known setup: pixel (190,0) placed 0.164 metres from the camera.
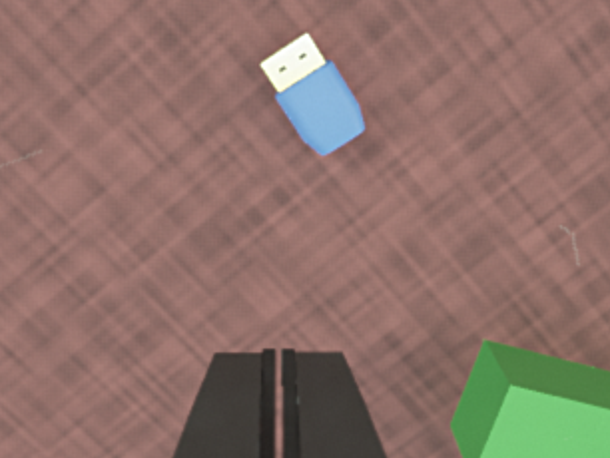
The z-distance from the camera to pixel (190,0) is 0.164 metres.
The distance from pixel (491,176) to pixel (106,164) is 0.087 metres.
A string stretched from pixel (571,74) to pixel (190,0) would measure 0.084 metres.
